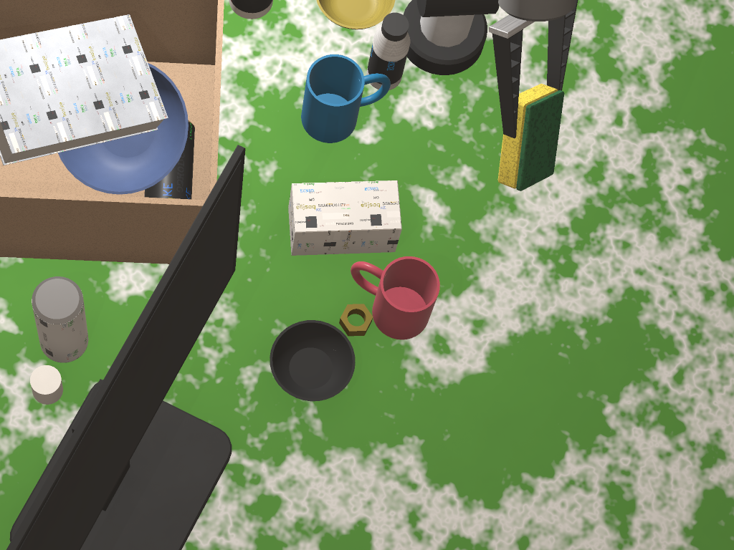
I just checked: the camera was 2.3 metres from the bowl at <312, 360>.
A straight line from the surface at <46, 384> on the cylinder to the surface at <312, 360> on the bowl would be 0.3 metres long.
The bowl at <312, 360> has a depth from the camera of 2.3 metres.
